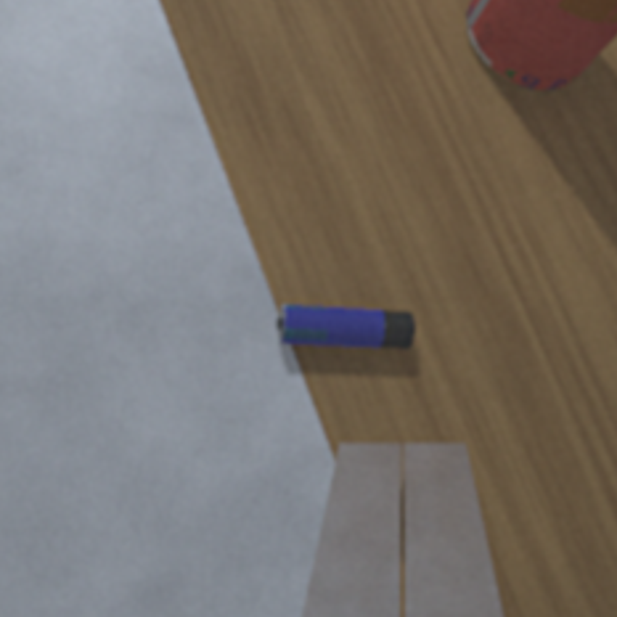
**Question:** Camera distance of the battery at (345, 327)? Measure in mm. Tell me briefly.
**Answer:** Its depth is about 269 mm.

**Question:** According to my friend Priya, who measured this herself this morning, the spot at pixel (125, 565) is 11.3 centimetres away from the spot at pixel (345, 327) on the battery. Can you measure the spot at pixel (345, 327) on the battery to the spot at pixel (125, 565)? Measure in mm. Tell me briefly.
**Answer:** It comes to 113 mm.

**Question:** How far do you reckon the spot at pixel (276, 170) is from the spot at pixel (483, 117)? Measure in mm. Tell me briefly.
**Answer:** It comes to 113 mm.

